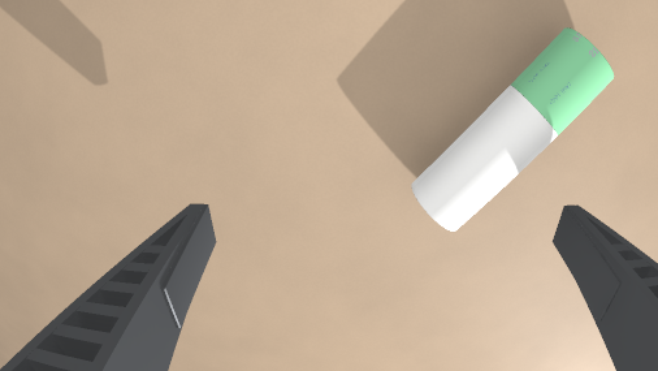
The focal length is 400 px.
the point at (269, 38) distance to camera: 11.2 cm
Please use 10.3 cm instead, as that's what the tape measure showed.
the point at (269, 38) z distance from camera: 10.3 cm
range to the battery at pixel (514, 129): 9.4 cm
